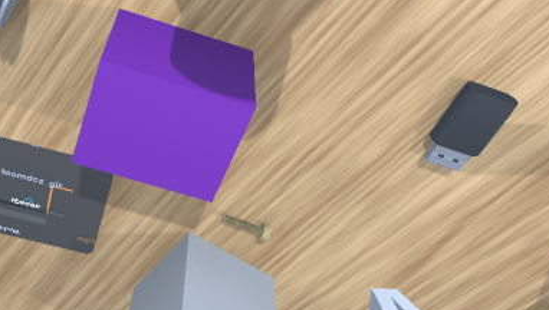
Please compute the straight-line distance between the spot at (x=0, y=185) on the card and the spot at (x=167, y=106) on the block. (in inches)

4.2

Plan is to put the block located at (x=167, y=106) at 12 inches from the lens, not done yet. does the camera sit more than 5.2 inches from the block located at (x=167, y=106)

Yep

